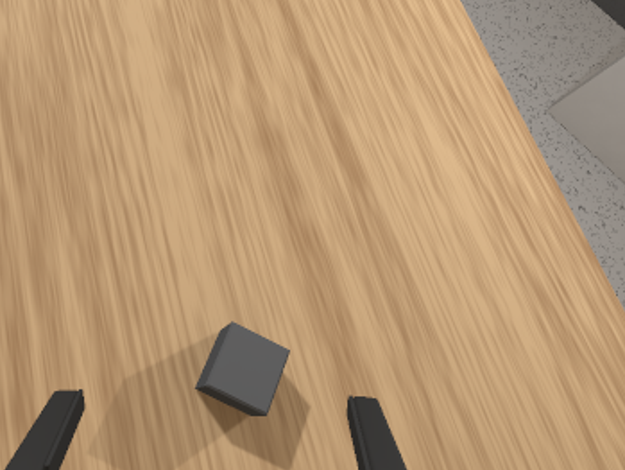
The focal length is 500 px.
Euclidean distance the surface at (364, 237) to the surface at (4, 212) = 19.6 cm
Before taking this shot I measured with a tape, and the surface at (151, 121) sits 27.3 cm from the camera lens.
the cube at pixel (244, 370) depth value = 22.1 cm
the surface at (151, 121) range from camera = 27.3 cm
